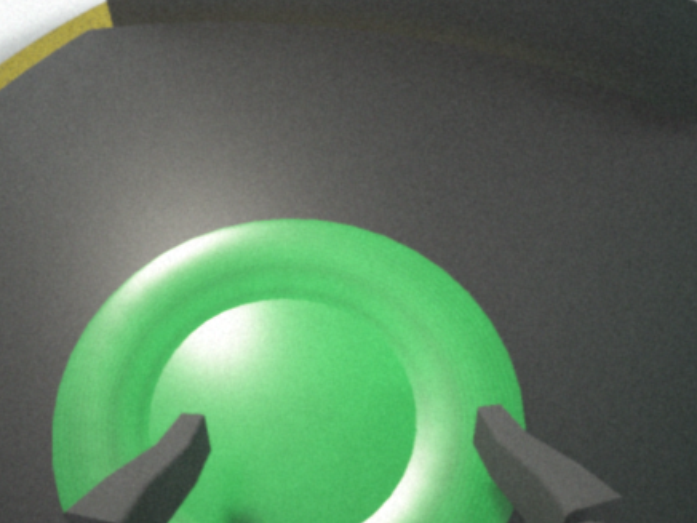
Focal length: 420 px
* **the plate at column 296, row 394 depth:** 17.1 centimeters.
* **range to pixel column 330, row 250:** 21.1 centimeters.
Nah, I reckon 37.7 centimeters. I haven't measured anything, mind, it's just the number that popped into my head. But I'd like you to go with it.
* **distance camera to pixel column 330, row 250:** 21.1 centimeters.
